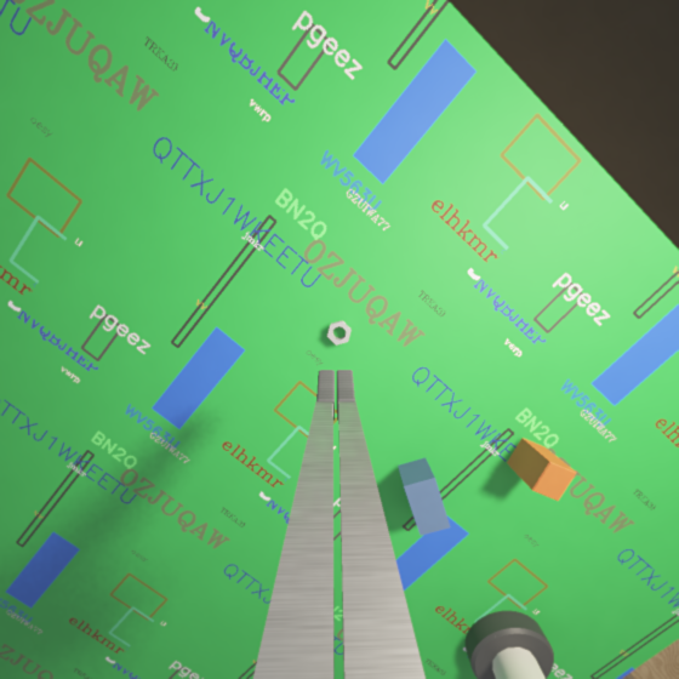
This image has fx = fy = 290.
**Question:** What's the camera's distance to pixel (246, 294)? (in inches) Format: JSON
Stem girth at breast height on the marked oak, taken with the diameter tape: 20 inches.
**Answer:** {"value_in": 10.5}

